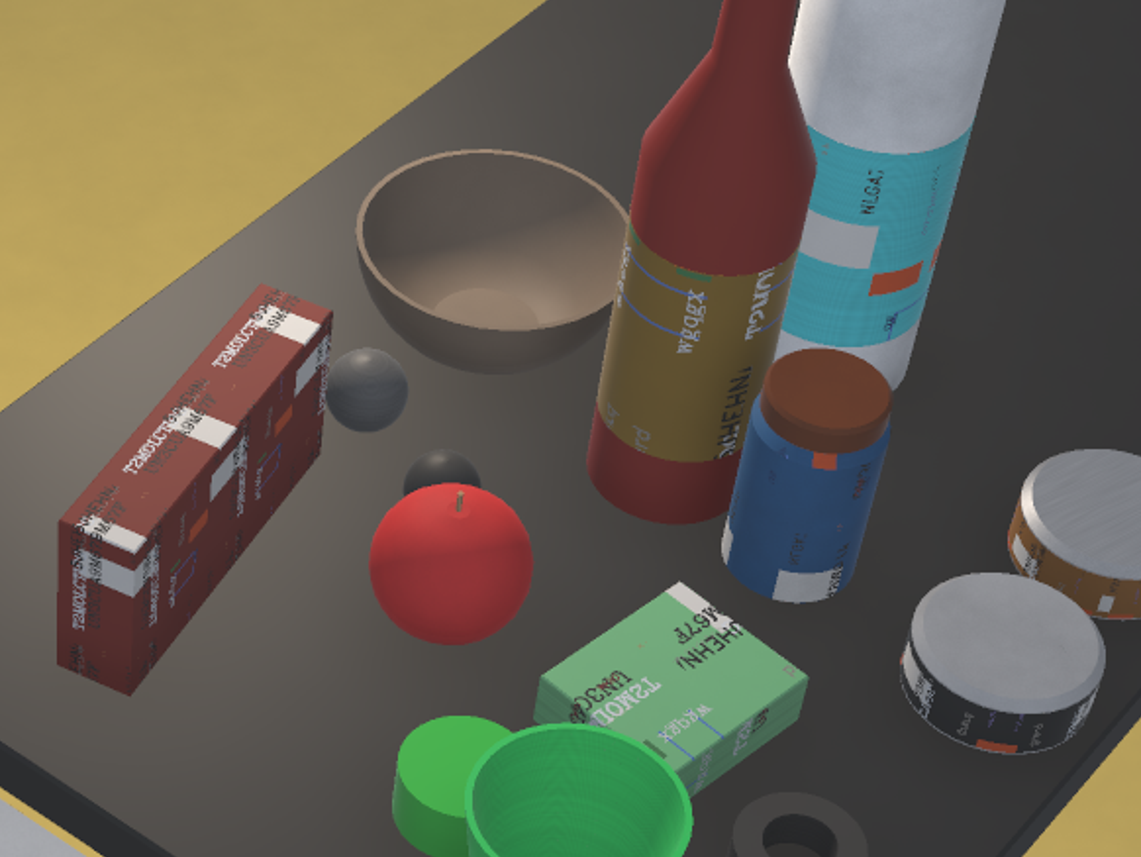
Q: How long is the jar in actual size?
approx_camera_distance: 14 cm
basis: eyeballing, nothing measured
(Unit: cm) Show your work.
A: Distance ~ 142.4 cm
Opposite edges: (773, 599), (839, 352)
Size in pixels = sqrt((839 - 773)**2 + (599 - 352)**2) = 256 px
Focal length ~ 3190 px
True size = distance * size in pixels / focal length = 142.4 * 256 / 3190 = 11.4 cm
